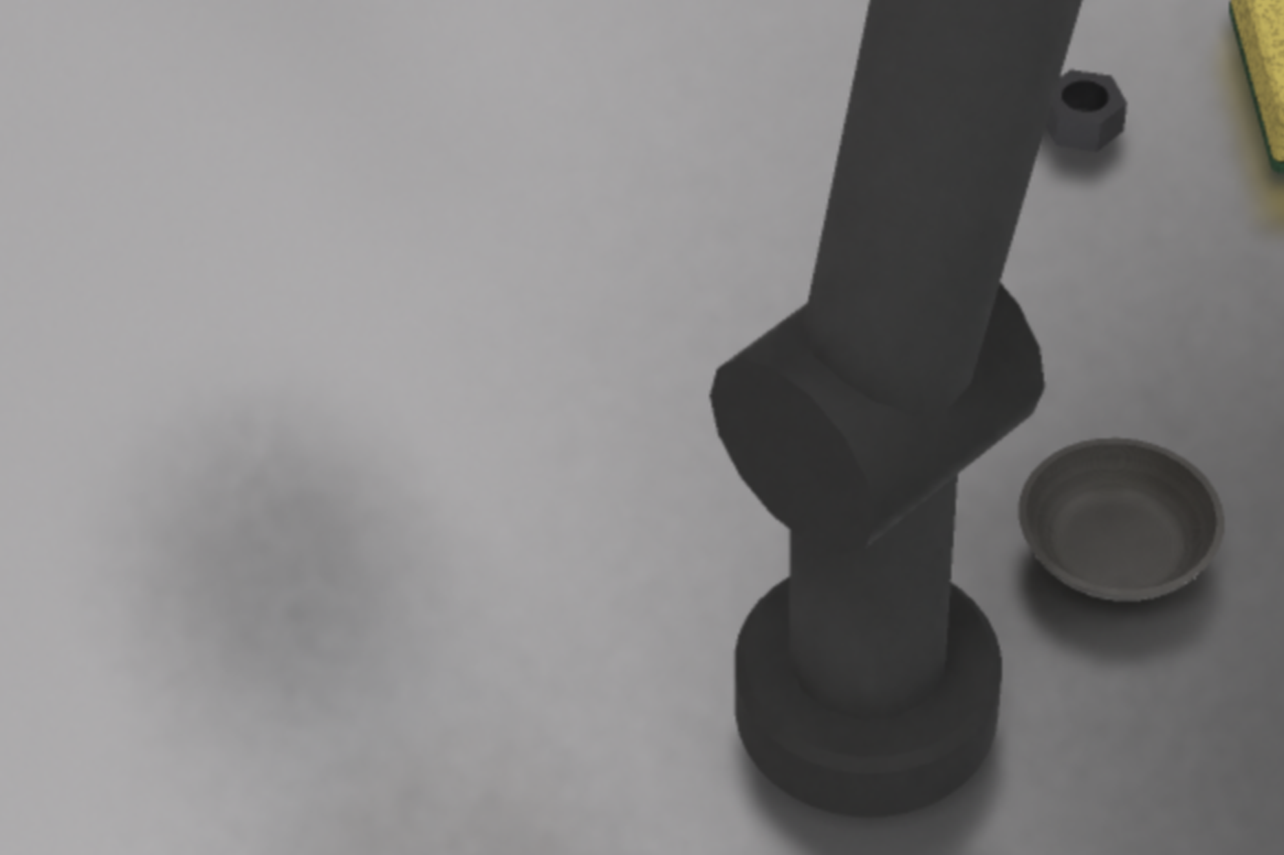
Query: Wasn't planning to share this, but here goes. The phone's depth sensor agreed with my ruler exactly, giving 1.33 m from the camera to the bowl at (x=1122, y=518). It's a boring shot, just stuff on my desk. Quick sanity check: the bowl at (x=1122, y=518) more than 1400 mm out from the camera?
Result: Nope
